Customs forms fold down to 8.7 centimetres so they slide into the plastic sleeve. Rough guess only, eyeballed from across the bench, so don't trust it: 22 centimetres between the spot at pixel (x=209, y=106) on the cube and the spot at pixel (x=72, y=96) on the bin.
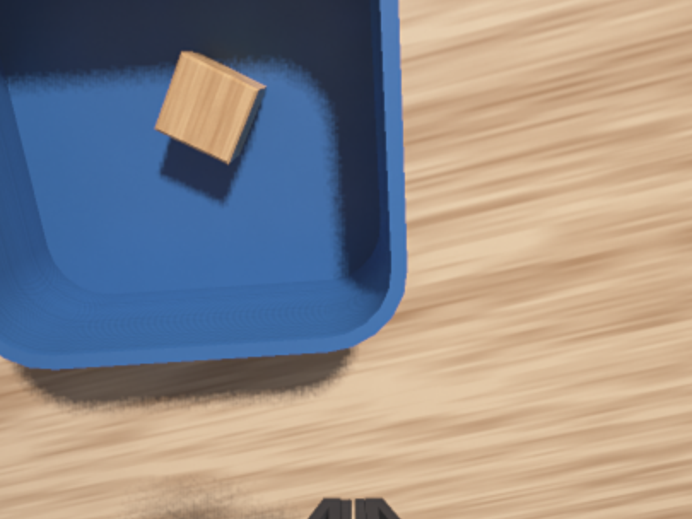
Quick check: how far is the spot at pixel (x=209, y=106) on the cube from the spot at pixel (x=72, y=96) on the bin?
6.7 centimetres.
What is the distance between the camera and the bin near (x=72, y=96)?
26 centimetres.
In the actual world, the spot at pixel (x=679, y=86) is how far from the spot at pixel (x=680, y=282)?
8.6 centimetres.
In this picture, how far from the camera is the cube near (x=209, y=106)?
23.3 centimetres.
